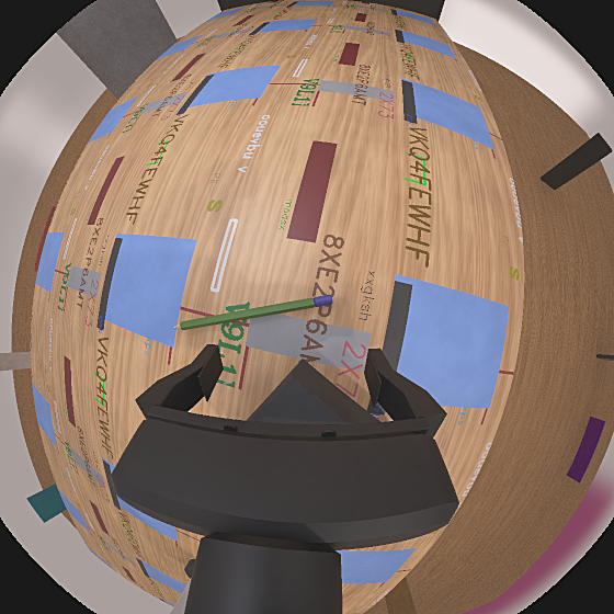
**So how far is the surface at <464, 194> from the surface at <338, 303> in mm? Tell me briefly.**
About 169 millimeters.

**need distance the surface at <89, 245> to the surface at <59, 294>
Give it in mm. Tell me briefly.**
About 102 millimeters.

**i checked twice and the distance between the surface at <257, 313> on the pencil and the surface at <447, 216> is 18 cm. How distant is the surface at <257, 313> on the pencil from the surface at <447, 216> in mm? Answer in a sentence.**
It comes to 180 millimeters.

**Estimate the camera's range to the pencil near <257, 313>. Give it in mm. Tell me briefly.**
Depth: 164 millimeters.

